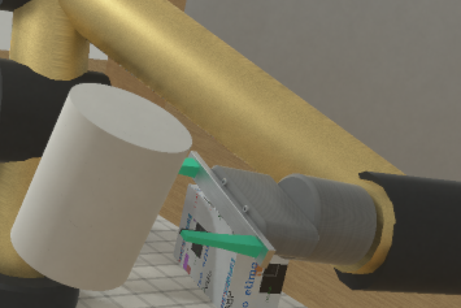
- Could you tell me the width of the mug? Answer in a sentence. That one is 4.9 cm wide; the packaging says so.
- The true width of the mug is 4.9 cm.
